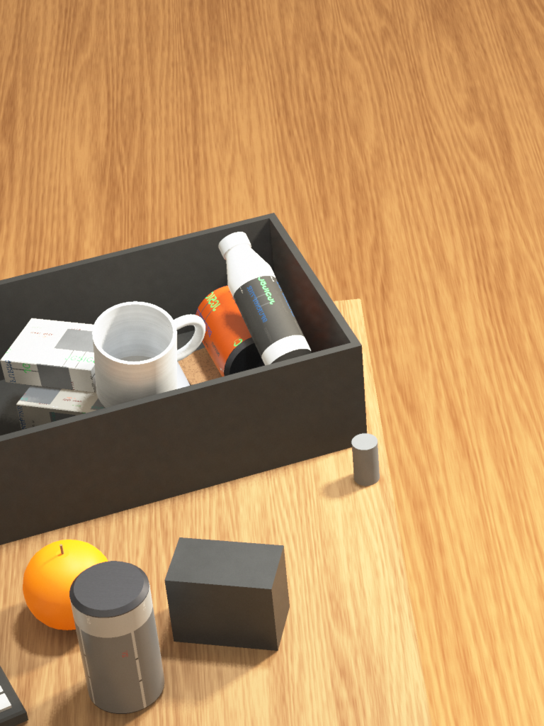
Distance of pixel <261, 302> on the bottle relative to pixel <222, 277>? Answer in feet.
0.7 ft.
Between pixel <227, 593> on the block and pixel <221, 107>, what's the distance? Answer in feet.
7.2 ft.
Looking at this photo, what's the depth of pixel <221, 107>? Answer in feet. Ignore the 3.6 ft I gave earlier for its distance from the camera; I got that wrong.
12.1 ft.
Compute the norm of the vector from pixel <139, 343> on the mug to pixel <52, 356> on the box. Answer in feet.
0.3 ft.
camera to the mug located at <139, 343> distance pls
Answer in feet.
5.9 ft.
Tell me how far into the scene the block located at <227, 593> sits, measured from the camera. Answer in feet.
5.2 ft.
